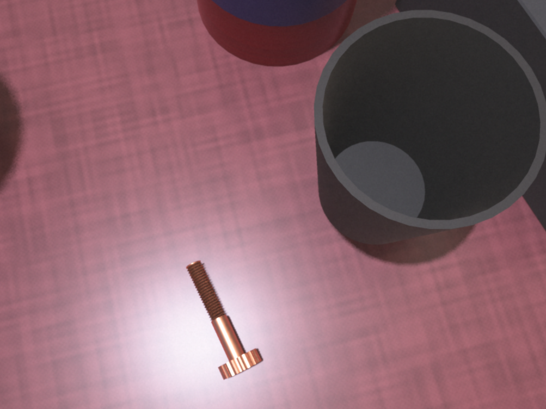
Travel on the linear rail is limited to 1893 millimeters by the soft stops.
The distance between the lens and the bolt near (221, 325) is 259 millimeters.
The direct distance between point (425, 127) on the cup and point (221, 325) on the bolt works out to 131 millimeters.
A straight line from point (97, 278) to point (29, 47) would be 133 millimeters long.
